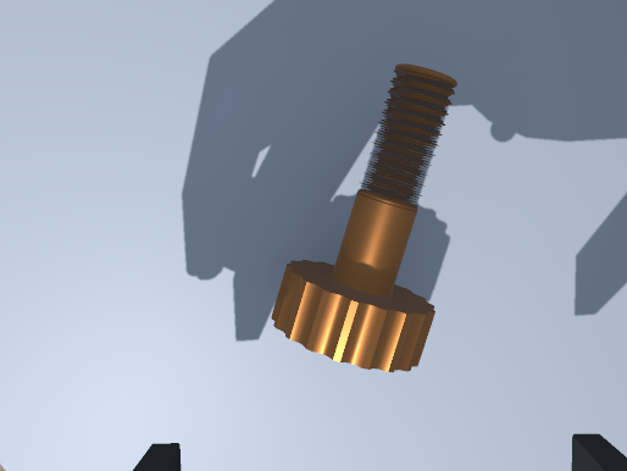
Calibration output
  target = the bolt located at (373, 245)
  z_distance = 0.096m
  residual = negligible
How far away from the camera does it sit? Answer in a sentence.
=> The camera sees the bolt located at (373, 245) at a depth of 0.096m.
